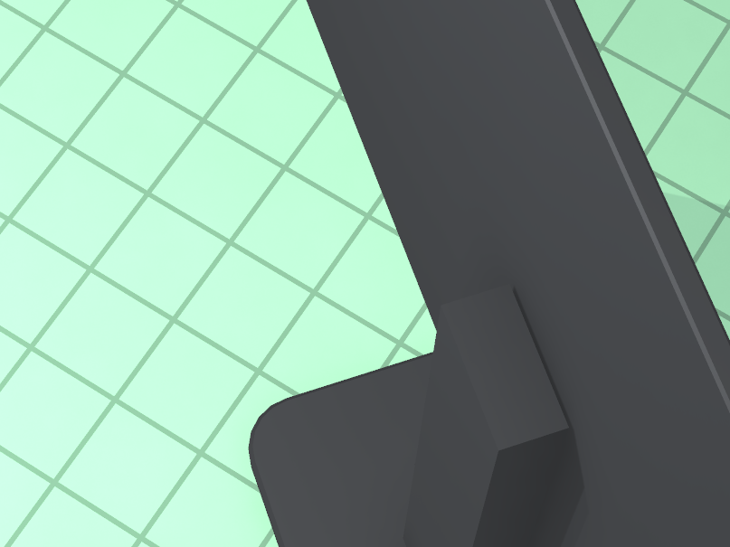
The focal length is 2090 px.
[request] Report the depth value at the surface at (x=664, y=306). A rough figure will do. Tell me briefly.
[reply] 22 in, roughly.
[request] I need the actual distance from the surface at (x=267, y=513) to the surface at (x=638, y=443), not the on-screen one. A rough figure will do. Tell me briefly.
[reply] Looks like 15 in.
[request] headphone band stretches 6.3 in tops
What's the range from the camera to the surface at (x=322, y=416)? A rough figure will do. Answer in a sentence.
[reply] The depth is 38 in.
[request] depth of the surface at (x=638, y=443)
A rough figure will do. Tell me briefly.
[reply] Maybe 24 in.
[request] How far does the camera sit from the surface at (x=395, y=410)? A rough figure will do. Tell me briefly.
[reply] Around 39 in.
